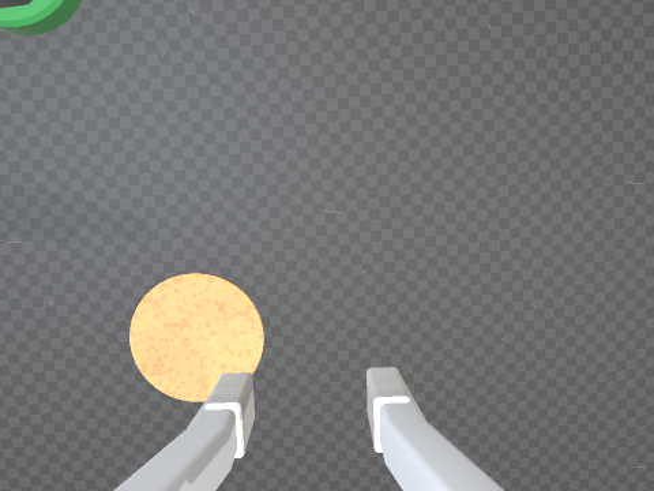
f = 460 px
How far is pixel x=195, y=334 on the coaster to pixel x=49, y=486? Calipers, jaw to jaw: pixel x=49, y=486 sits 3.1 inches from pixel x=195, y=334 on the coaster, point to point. 3.1 inches.
